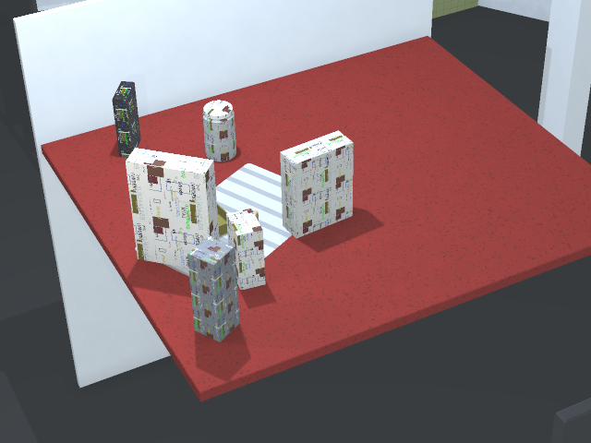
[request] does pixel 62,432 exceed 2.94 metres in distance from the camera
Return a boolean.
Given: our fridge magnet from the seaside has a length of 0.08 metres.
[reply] True.
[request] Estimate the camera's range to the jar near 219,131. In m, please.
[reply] About 3.21 metres.
